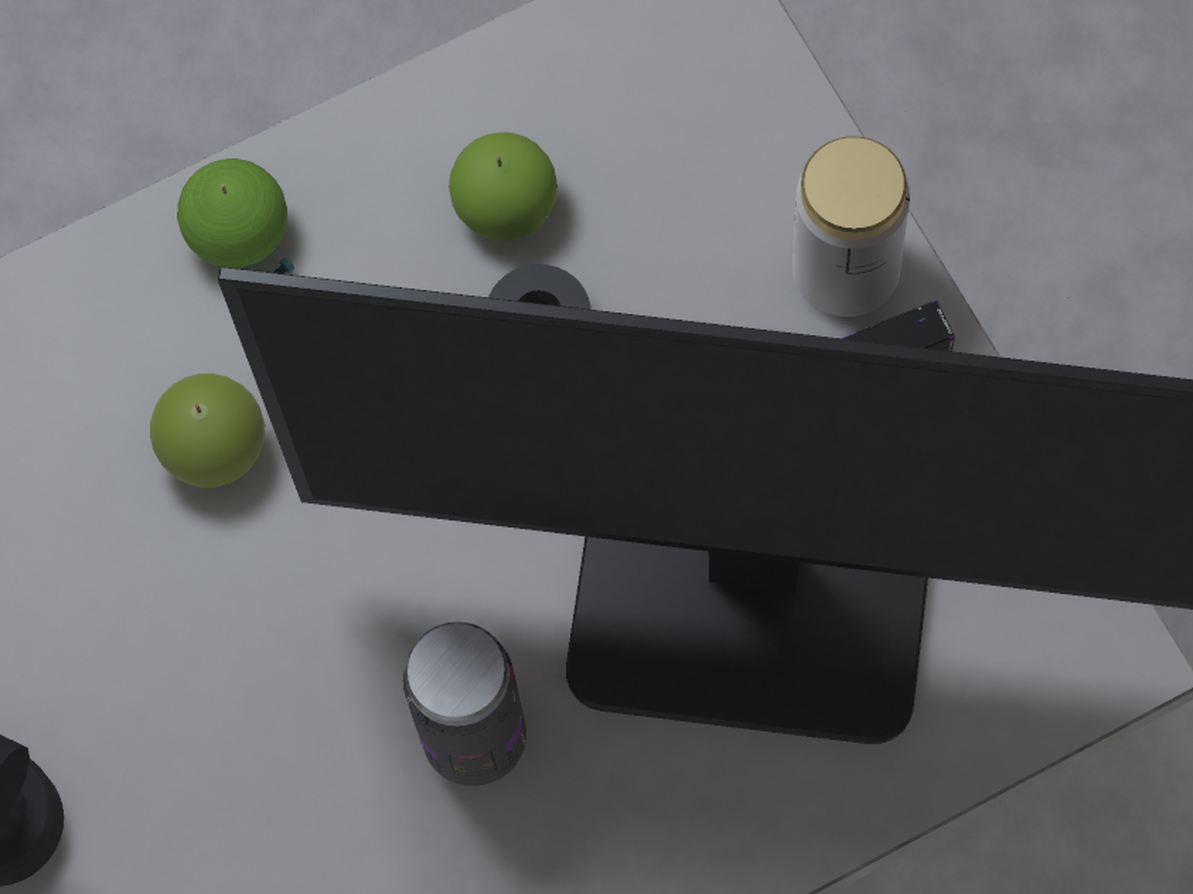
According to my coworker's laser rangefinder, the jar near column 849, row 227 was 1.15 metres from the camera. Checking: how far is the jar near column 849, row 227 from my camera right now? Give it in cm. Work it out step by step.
Depth ≈ 115.0 cm (from the question)
So the depth is 115.0 cm.
